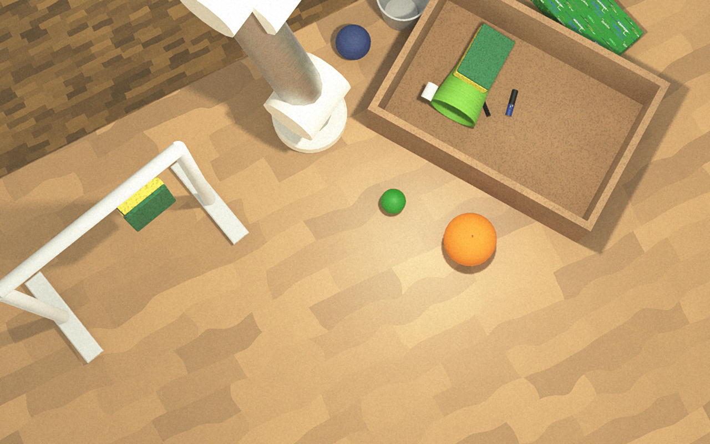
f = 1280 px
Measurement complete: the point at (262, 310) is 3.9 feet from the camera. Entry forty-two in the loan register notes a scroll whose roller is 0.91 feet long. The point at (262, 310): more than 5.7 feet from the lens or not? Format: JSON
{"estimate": false}

